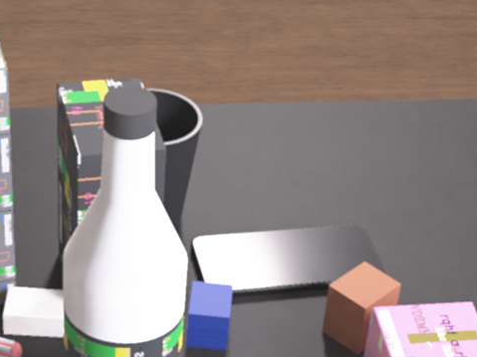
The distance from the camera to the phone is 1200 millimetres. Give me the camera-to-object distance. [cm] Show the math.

Distance from the camera ≈ 120.0 cm (your figure)
So the depth is 120.0 cm.
